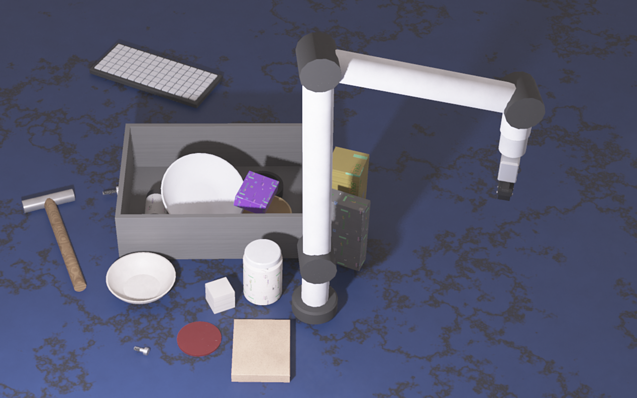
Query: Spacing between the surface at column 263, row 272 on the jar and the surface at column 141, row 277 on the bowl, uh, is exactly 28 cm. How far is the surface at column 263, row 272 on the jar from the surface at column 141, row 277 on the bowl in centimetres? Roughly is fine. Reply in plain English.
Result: Taking depth into account, the surface at column 263, row 272 on the jar and the surface at column 141, row 277 on the bowl are 28 cm apart.
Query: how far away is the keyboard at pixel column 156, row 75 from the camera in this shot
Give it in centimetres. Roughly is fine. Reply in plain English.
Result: The camera sees the keyboard at pixel column 156, row 75 at a depth of 298 cm.
